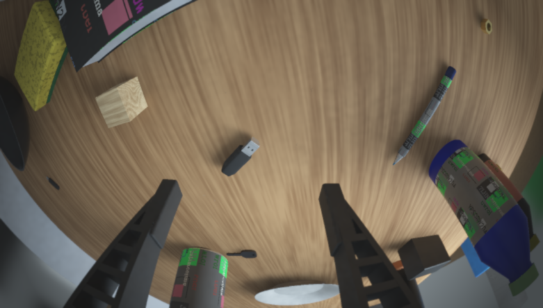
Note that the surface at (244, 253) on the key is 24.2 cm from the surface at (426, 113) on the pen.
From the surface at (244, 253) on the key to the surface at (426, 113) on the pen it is 24.2 cm.
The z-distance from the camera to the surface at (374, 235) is 21.8 cm.
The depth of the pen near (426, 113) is 11.5 cm.
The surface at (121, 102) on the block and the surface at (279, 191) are 13.4 cm apart.
